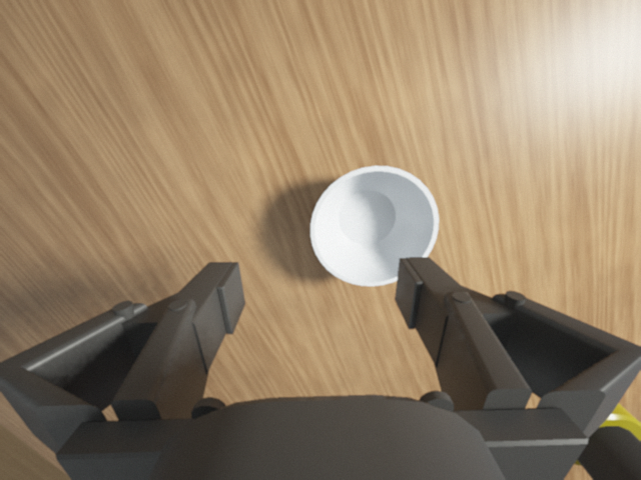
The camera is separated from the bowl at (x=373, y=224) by 20.7 cm.
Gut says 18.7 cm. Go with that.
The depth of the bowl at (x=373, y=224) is 20.7 cm.
